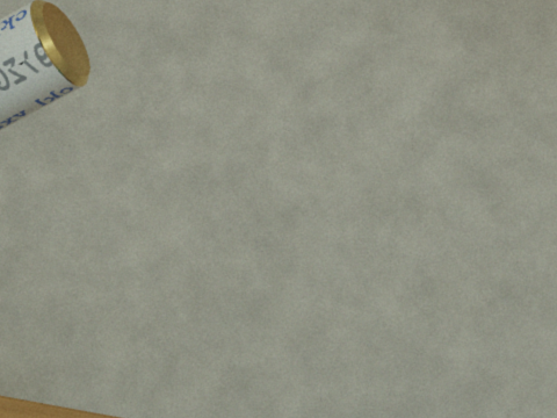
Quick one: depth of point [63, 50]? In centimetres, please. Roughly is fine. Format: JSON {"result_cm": 73}
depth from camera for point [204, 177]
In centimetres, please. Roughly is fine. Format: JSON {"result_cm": 193}
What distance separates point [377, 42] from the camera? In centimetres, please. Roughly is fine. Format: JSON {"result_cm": 200}
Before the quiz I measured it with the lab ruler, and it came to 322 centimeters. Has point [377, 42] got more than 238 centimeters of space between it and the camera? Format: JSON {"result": true}
